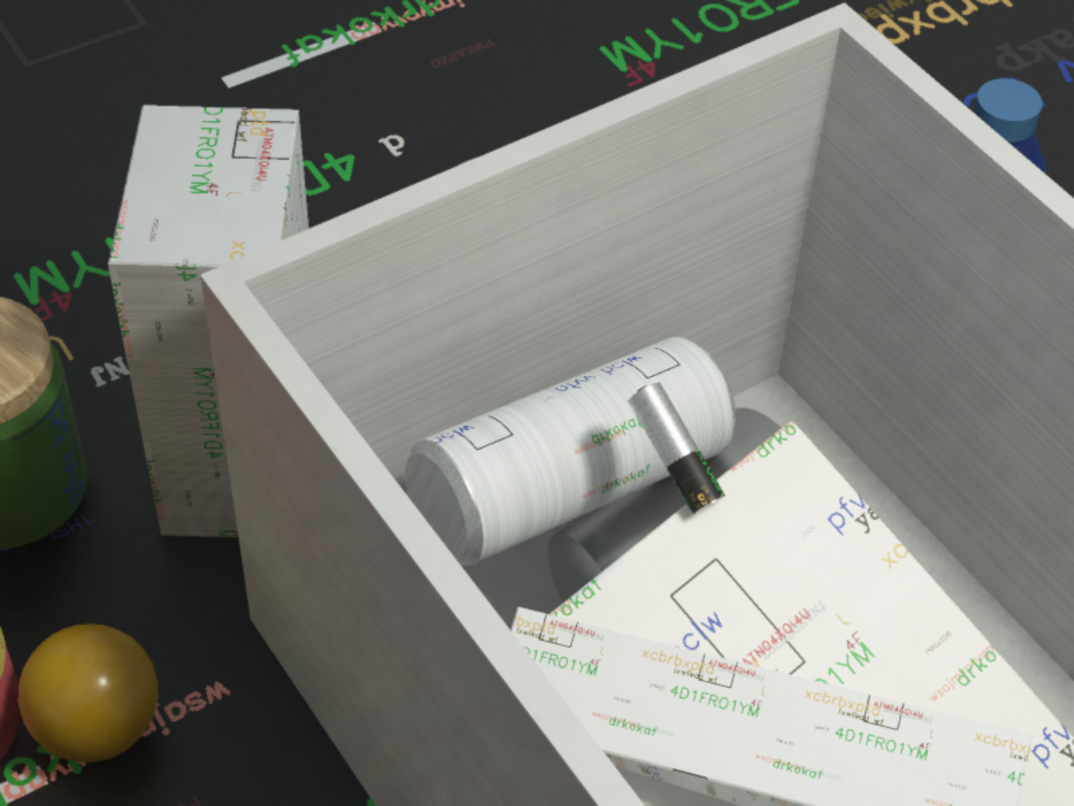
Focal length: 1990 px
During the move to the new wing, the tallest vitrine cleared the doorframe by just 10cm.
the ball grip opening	6cm.
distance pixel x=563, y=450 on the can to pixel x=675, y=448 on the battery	6cm.
